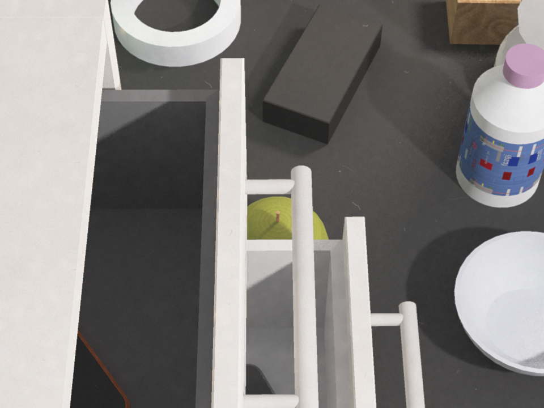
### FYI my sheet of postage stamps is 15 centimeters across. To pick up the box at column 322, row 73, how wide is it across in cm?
~6 centimeters.

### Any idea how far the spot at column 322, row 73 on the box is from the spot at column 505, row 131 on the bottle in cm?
~17.4 centimeters.

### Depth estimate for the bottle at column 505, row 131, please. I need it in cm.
~82.6 centimeters.

